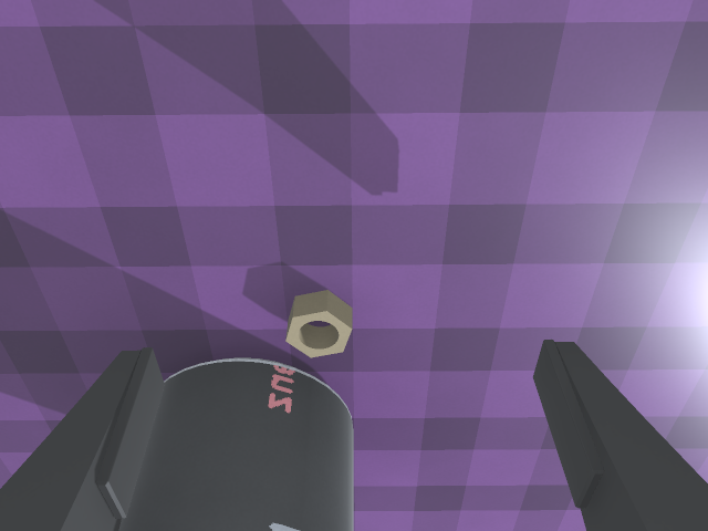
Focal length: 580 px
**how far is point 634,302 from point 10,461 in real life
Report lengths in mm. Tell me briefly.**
Roughly 214mm.

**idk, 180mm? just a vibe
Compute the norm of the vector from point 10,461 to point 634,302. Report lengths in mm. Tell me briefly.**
Approximately 214mm.

